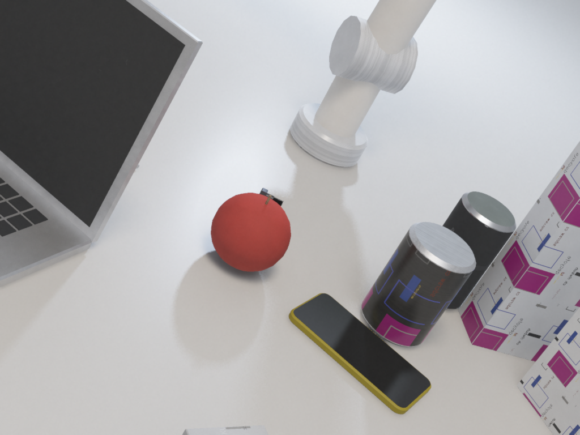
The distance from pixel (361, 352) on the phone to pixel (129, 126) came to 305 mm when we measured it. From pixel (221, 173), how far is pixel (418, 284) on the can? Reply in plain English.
279 mm
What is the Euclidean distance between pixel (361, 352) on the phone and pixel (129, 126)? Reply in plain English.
According to the information above, 305 mm.
